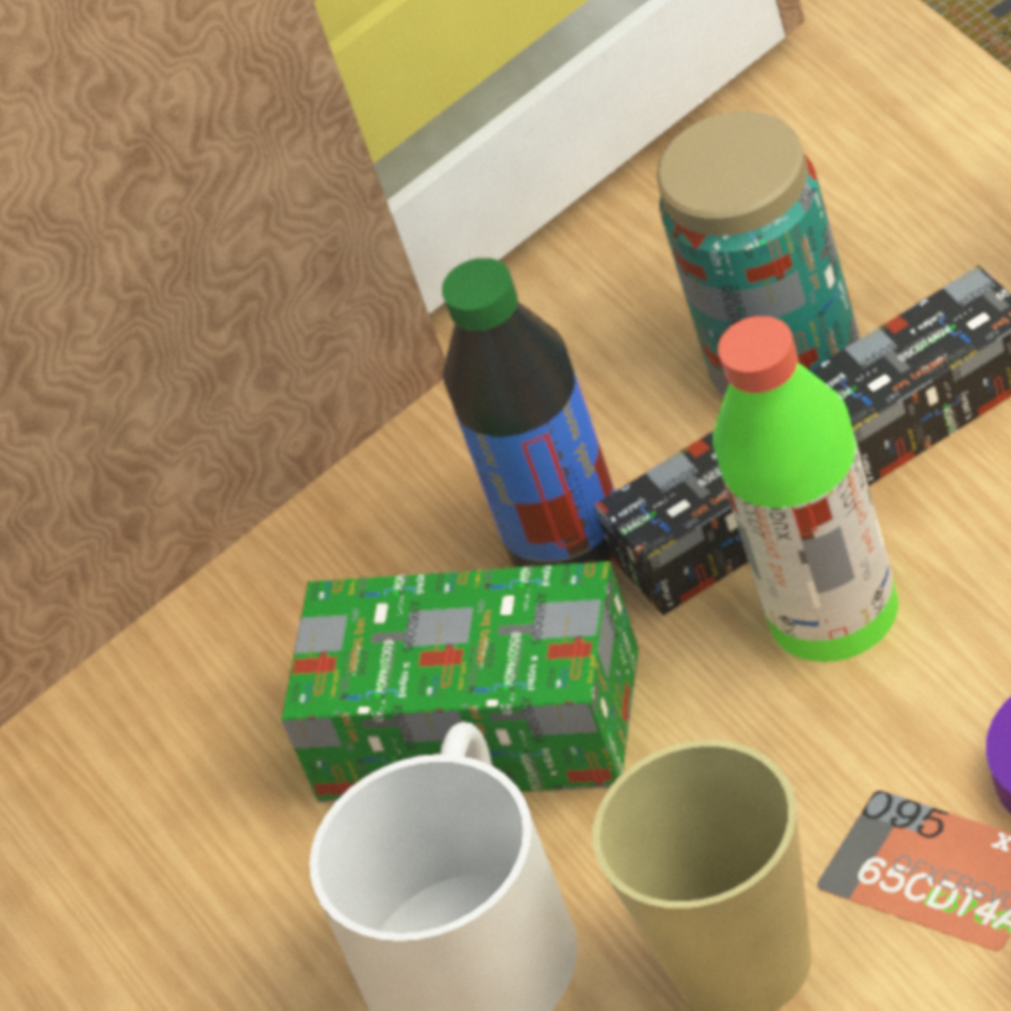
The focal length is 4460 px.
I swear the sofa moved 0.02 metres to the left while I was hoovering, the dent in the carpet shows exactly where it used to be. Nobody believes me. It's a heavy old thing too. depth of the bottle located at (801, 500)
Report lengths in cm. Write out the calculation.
Real size: about 5.5 cm
Edge pixels: (733, 508), (862, 468)
Size in the image = sqrt((862 - 733)^2 + (508 - 468)^2) = 135 px
Depth = focal length * real size / size in the image = 4460 * 5.5 / 135 = 181.7 cm
